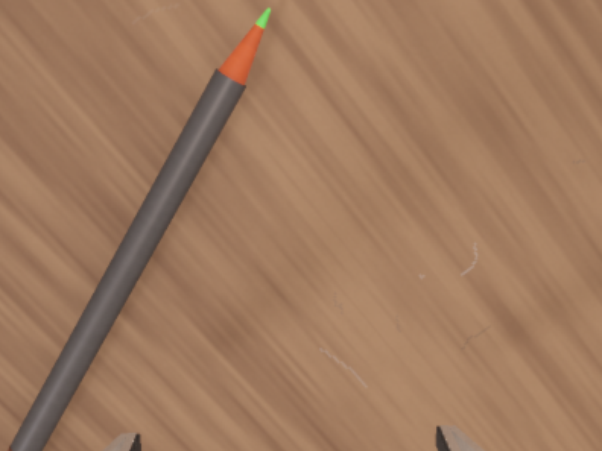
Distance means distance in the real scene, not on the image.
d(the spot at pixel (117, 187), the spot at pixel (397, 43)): 0.075 m
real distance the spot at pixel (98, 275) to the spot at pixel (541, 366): 0.118 m
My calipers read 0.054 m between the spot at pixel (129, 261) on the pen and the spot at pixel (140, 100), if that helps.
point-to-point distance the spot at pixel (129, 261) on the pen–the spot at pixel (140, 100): 0.054 m
